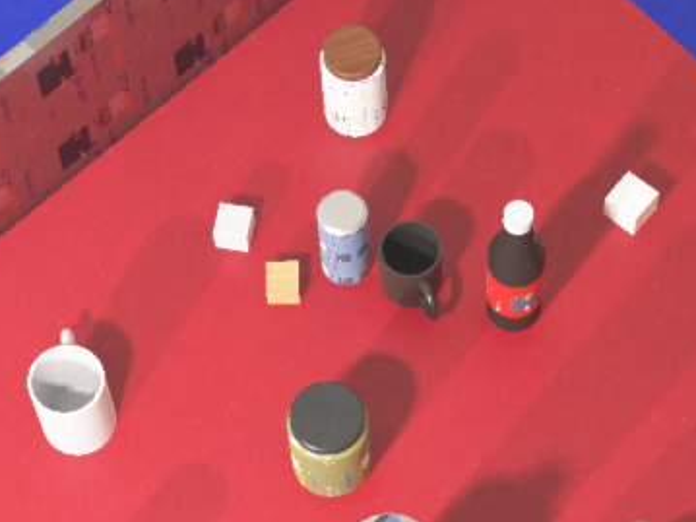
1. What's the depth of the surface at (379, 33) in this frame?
313 centimetres
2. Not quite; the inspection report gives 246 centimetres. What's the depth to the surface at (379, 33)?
246 centimetres
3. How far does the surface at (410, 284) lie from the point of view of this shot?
230 centimetres
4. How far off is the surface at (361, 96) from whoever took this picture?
235 centimetres
